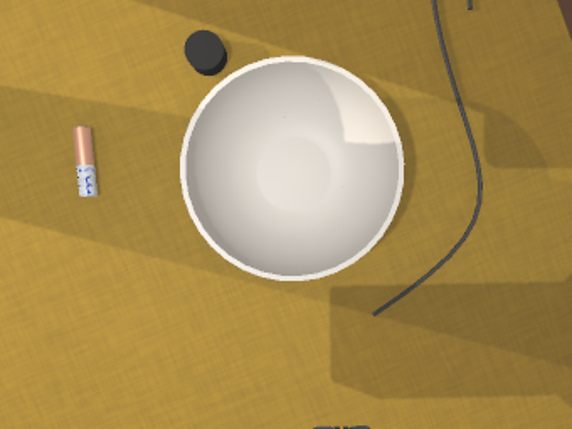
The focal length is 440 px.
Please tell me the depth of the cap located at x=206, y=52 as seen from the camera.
27.9 centimeters
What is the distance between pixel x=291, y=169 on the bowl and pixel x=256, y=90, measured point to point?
5.5 centimeters
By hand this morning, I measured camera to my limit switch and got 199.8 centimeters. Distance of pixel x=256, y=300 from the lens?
29.8 centimeters
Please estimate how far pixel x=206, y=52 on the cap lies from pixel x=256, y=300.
16.2 centimeters
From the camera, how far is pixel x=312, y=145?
28.9 centimeters
